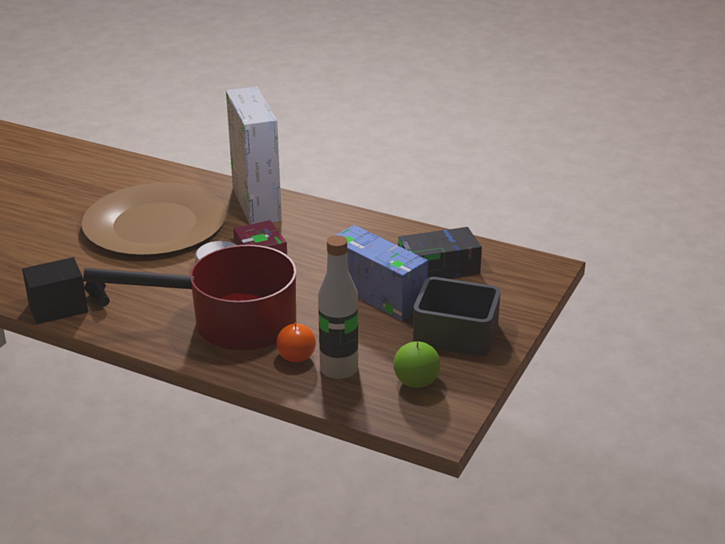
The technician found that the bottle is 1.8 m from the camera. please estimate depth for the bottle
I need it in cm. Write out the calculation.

Distance ≈ 180.0 cm (given)
Answer: 180.0 cm
